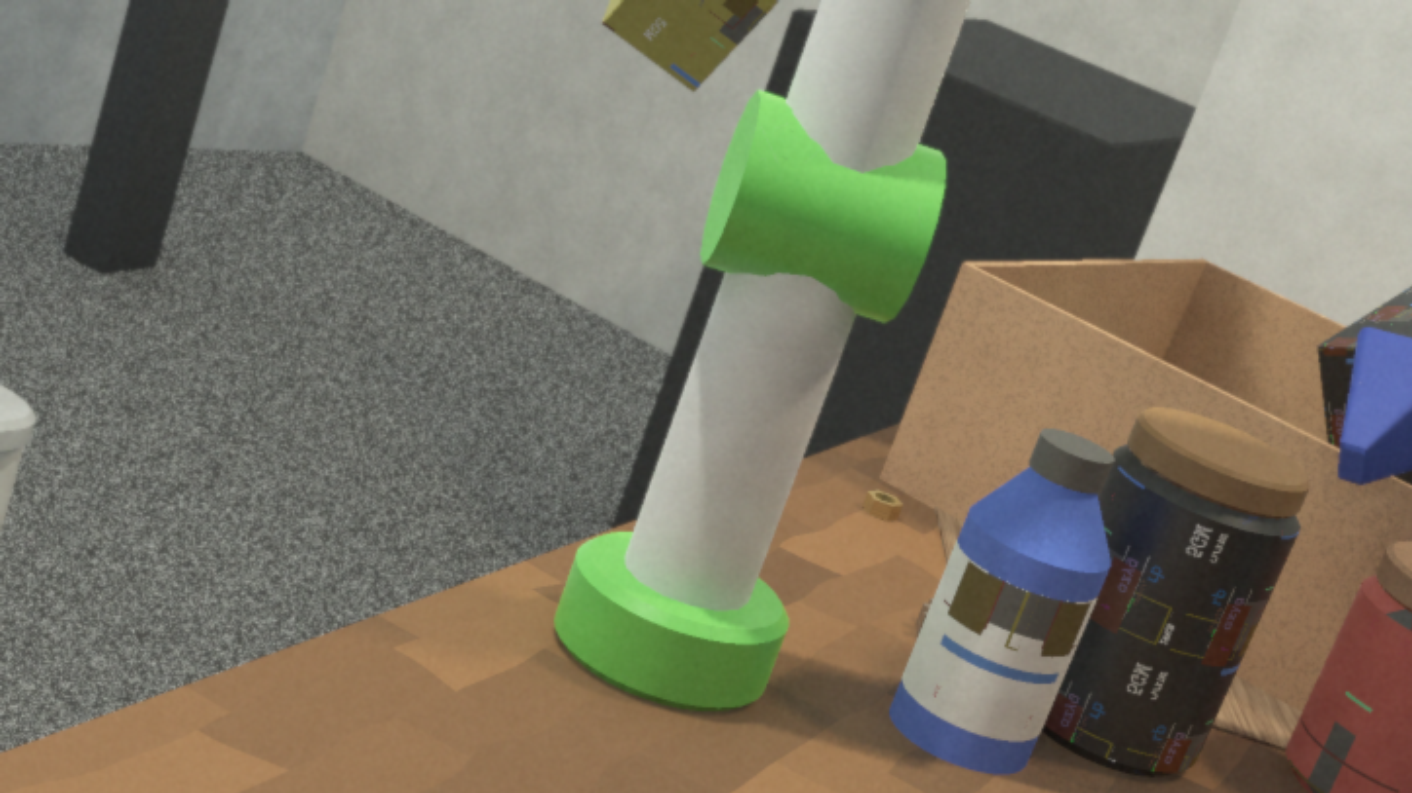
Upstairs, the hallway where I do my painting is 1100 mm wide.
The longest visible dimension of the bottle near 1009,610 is 135 mm.
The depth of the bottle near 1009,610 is 895 mm.
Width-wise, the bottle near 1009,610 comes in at 57 mm.
